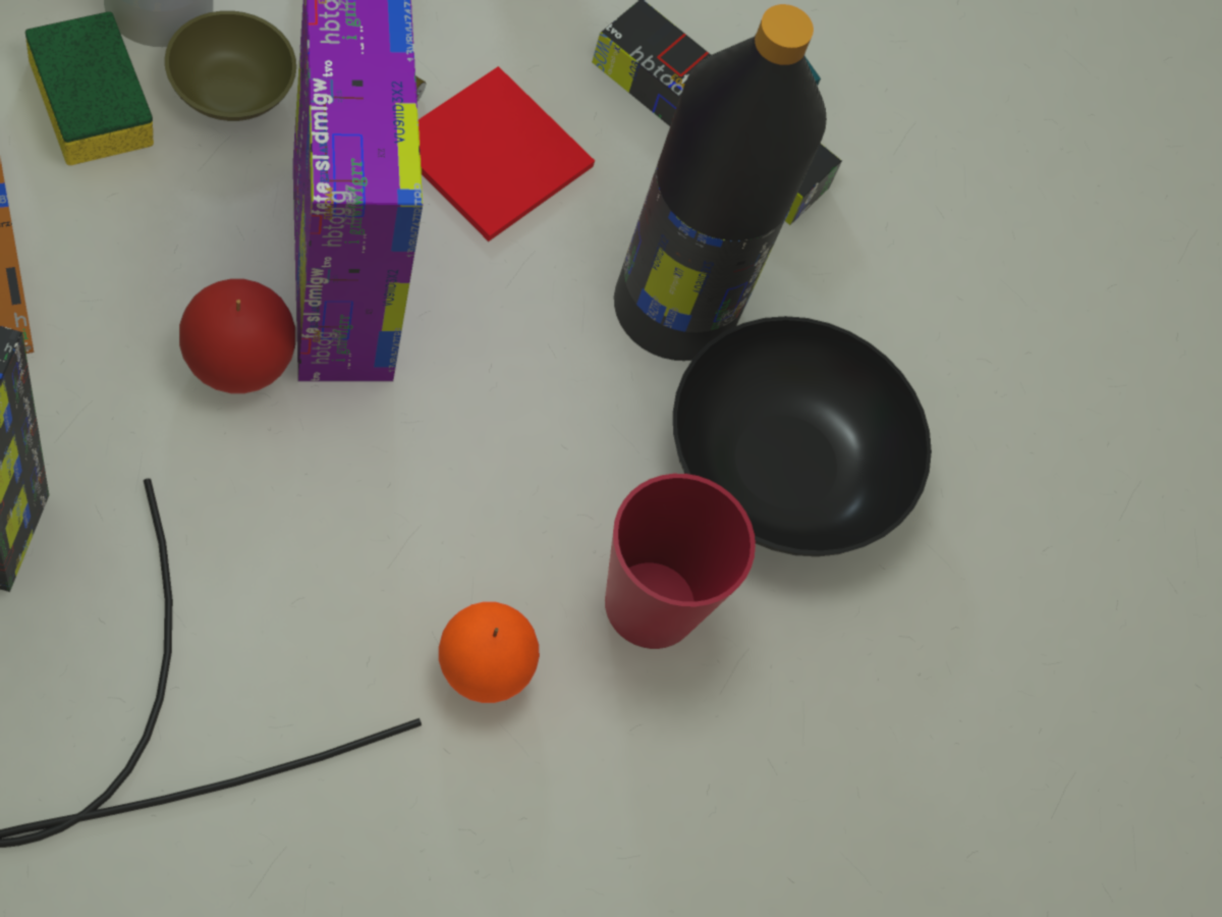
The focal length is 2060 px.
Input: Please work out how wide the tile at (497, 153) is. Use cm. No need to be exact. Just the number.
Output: 10
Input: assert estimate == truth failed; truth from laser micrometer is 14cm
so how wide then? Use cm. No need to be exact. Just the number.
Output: 14
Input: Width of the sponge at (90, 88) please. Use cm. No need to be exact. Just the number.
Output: 9
